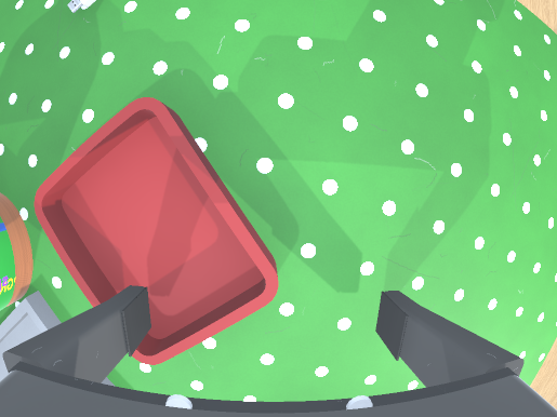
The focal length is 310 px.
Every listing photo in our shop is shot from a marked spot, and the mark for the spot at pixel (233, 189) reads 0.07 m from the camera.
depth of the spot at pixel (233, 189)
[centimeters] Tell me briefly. That's 7 cm.
